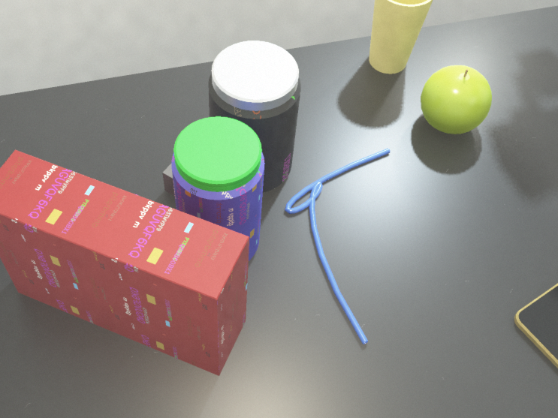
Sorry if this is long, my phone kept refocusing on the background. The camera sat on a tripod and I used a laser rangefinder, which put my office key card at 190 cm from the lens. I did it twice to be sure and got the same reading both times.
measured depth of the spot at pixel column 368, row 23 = 132 cm
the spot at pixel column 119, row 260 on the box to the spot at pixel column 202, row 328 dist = 9 cm
